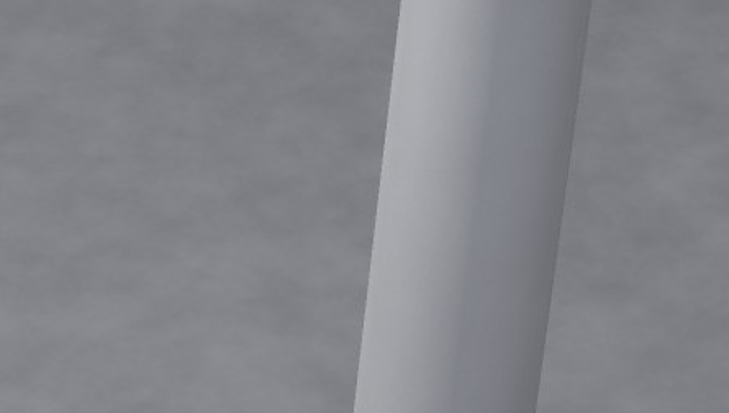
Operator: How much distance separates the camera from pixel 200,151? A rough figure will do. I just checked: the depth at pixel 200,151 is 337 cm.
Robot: 337 cm.
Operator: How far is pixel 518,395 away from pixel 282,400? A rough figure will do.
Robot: 193 cm.
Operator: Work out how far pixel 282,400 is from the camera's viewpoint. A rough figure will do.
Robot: 308 cm.
